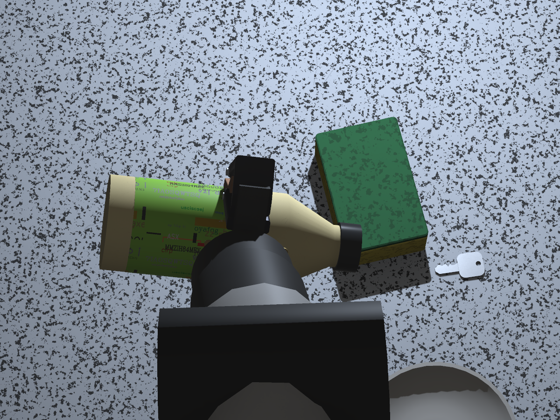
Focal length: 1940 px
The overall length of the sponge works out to 0.11 m.
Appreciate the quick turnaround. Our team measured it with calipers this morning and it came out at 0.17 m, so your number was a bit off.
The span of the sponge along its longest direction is 0.17 m.
